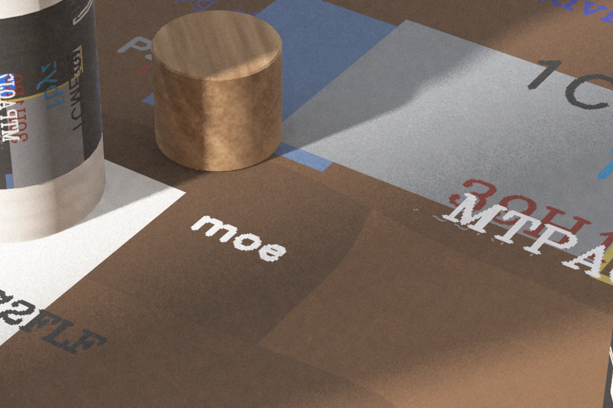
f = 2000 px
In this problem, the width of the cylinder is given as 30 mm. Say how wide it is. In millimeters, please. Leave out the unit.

30

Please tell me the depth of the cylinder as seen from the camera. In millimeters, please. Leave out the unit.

459

